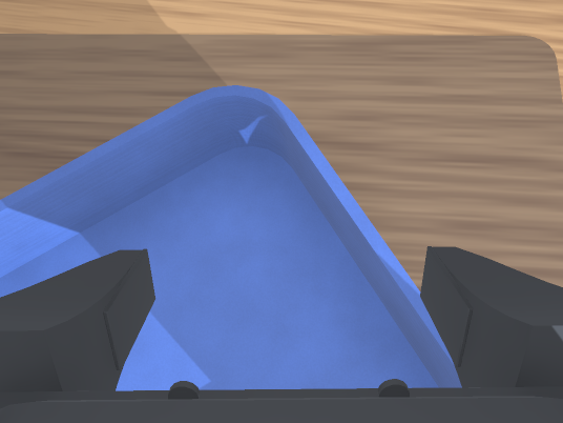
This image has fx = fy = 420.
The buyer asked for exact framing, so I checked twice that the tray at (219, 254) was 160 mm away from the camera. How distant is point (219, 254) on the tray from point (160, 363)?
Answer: 44 mm
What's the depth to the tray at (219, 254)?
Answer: 160 mm
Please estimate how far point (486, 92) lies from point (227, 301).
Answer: 137 mm
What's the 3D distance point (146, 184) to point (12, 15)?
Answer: 135 mm
